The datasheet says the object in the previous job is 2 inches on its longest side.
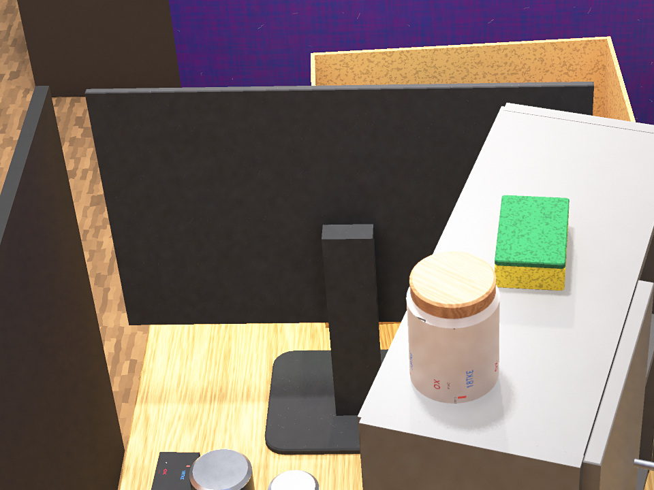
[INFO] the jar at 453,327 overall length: 5 inches
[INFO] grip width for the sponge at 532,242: 2 inches
